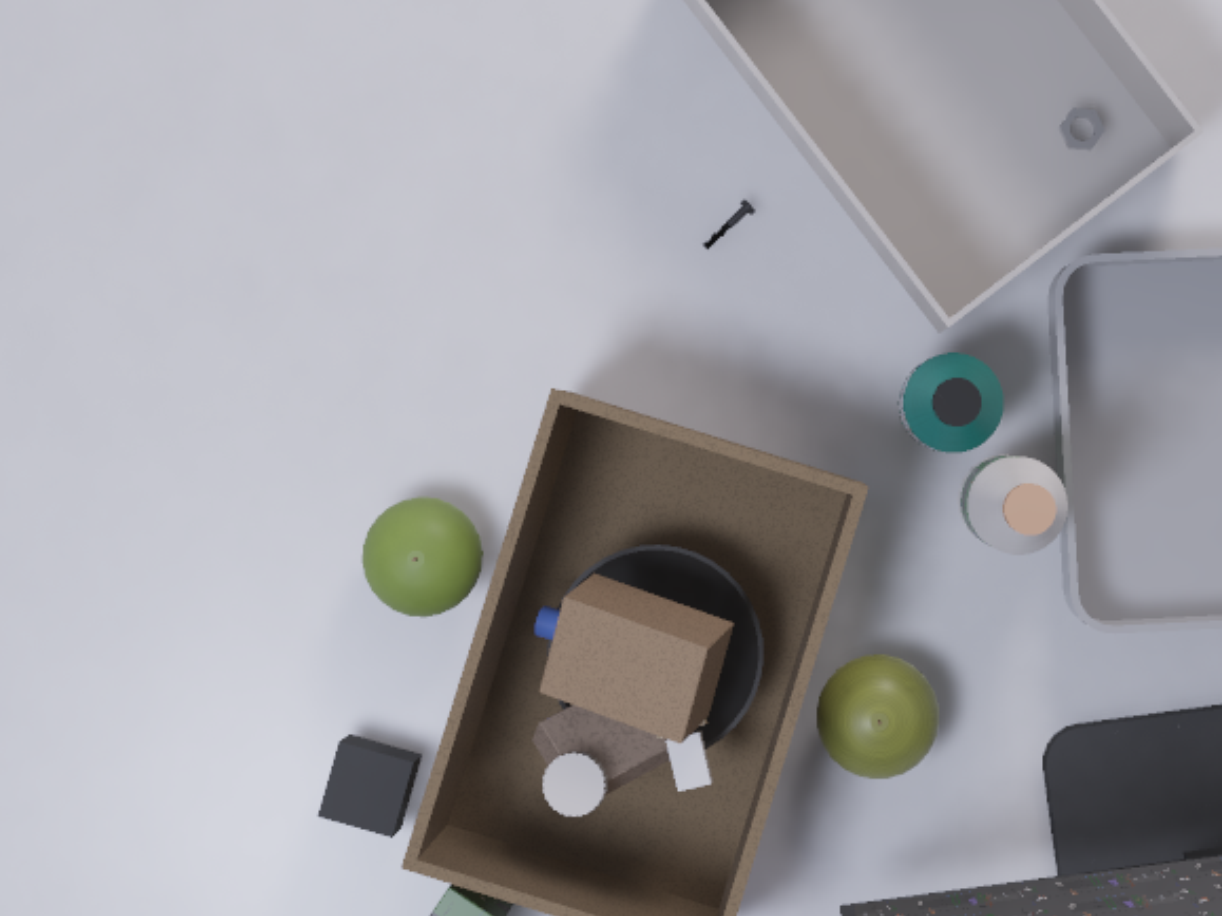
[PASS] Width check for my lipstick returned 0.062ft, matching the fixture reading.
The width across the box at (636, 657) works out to 0.3ft.
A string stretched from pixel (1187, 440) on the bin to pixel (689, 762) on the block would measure 1.3ft.
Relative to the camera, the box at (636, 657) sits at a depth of 6.1ft.
